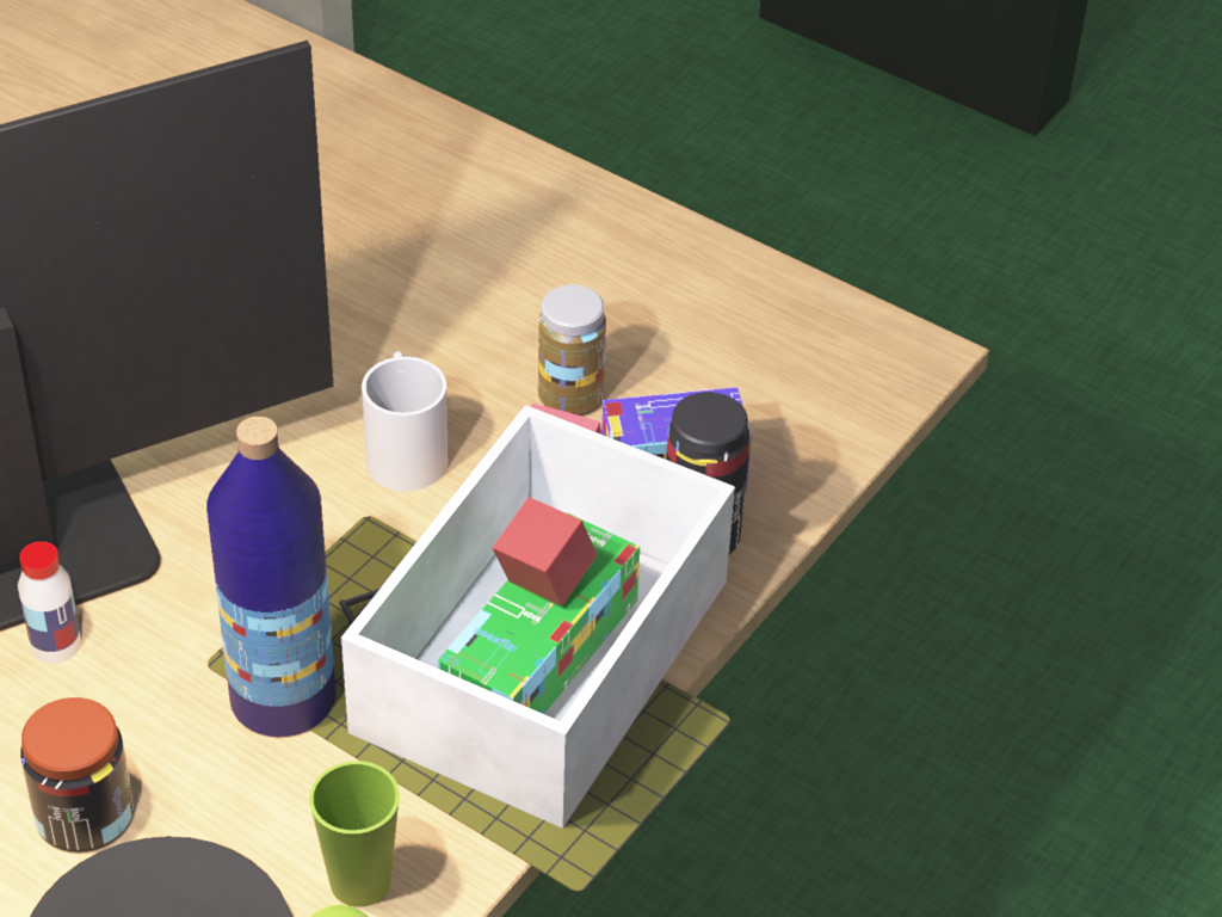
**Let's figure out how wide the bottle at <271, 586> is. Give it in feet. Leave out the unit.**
0.3

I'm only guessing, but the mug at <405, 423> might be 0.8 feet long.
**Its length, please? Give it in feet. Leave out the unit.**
0.4

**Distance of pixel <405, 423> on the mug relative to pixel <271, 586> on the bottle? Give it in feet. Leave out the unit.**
1

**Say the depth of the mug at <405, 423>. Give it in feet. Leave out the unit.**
7.4

